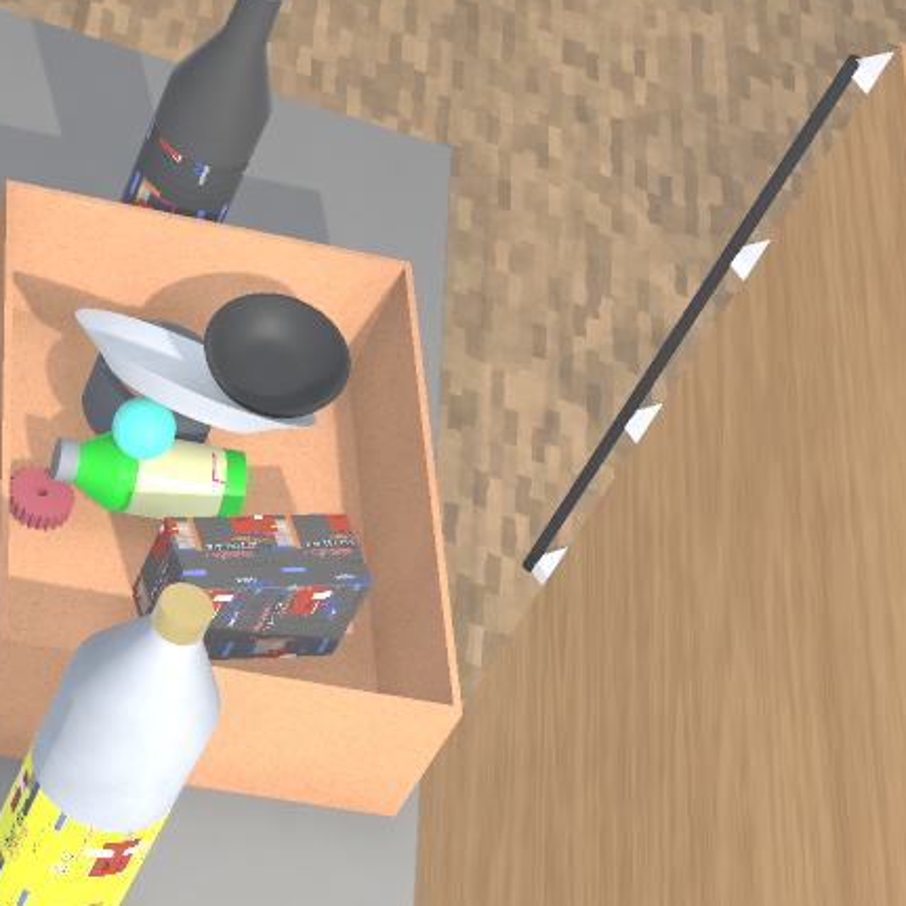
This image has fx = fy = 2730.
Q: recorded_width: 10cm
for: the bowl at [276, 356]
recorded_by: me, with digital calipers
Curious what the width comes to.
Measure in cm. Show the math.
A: True size: about 10.0 cm (as stated)
Answer: 10.0 cm
